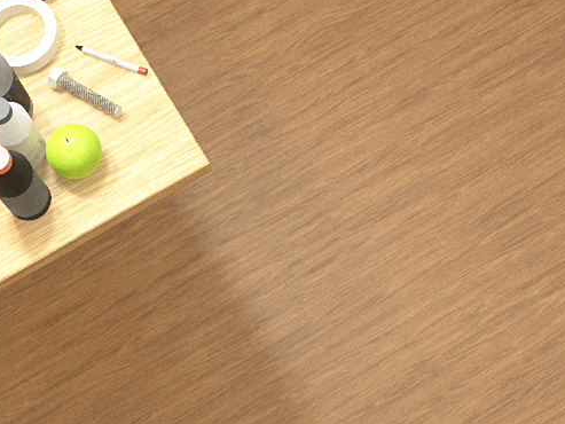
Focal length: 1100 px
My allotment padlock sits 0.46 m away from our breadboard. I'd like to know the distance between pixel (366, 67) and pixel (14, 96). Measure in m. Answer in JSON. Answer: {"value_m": 0.98}
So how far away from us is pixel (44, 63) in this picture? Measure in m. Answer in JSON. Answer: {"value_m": 1.43}
